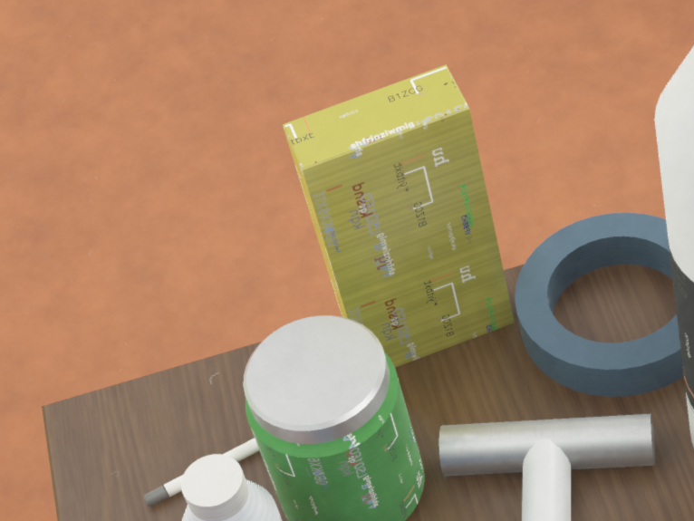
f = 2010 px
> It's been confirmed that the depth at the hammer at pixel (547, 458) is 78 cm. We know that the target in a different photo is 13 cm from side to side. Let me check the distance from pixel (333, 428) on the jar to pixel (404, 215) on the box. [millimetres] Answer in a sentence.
In the real scene, pixel (333, 428) on the jar and pixel (404, 215) on the box are separated by 97mm, point to point.
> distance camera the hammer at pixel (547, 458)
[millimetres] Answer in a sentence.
The distance from the camera to the hammer at pixel (547, 458) is 780mm.
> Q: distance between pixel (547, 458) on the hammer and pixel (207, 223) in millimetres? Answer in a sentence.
The distance from pixel (547, 458) on the hammer to pixel (207, 223) is 885mm.
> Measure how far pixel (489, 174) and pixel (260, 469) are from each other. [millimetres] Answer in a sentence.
Pixel (489, 174) and pixel (260, 469) are 813mm apart.
